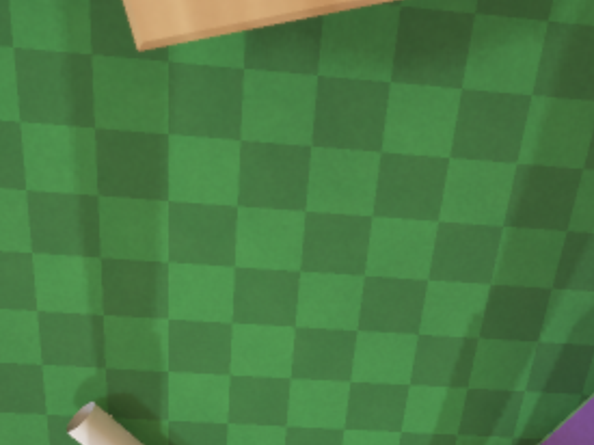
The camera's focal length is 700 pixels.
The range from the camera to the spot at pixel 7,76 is 10.2 cm.
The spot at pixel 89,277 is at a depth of 11.5 cm.
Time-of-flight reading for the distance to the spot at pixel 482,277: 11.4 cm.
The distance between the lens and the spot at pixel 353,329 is 11.8 cm.
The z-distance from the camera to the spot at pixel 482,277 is 11.4 cm.
